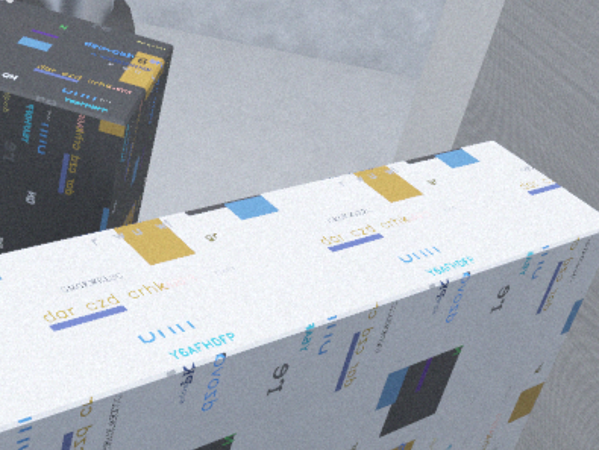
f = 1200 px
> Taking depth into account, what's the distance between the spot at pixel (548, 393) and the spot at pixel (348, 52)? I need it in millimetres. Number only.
2317
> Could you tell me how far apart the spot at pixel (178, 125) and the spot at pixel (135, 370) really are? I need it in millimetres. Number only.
2380
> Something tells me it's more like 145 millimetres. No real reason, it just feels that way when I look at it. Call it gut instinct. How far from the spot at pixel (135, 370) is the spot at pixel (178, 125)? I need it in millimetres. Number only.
2380
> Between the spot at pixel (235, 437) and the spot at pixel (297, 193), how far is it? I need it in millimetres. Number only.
76
